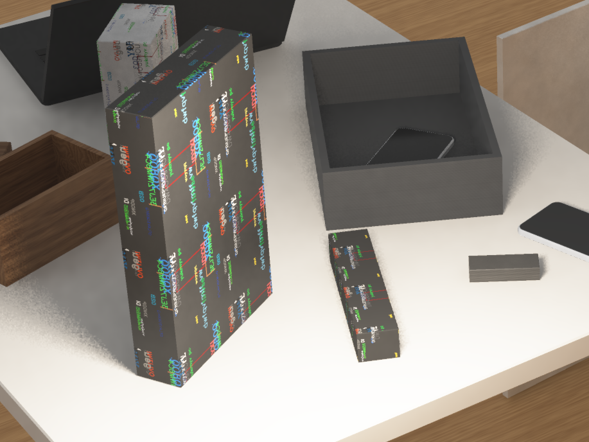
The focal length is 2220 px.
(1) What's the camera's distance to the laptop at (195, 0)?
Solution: 271 centimetres
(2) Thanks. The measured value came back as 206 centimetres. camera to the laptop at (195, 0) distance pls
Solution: 206 centimetres
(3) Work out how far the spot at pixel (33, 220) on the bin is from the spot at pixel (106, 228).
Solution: 9 centimetres
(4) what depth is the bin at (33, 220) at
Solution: 185 centimetres
